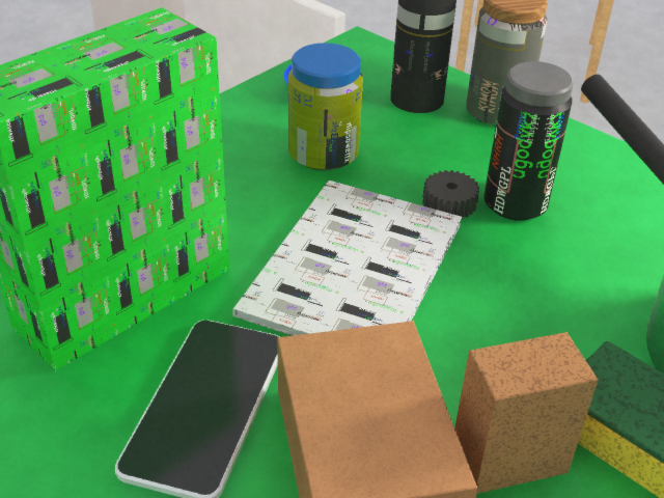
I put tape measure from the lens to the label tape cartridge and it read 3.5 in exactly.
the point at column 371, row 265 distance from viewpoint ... 30.9 in
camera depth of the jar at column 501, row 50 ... 36.1 in
